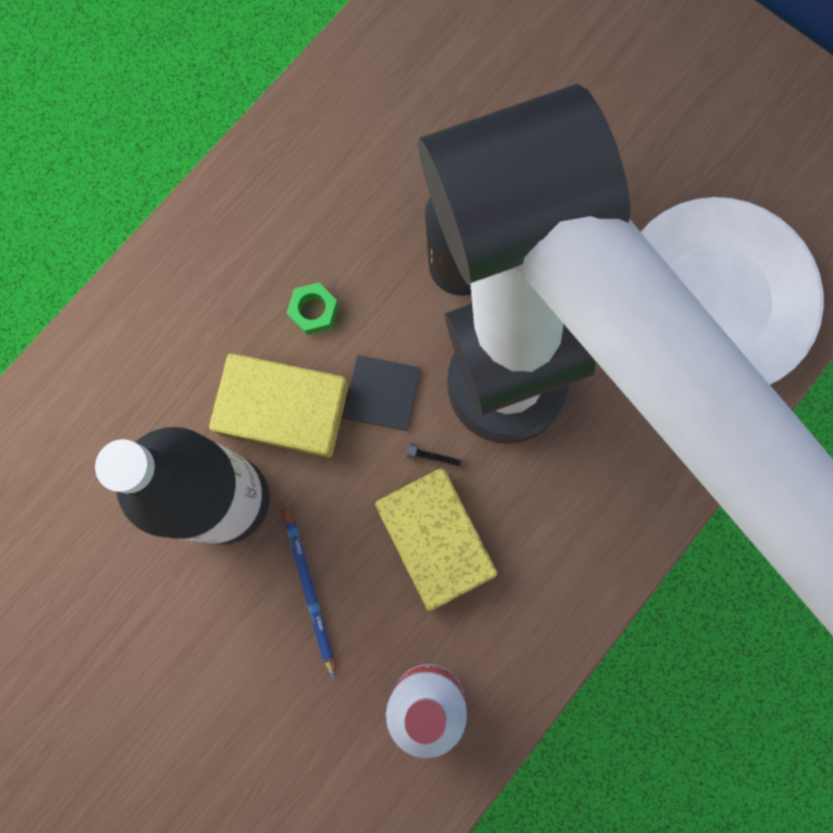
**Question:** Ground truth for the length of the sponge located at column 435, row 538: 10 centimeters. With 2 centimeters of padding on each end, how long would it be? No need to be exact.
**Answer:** 14 centimeters.

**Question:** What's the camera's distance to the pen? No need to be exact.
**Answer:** 92 centimeters.

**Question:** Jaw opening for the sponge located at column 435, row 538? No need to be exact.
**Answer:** 7 centimeters.

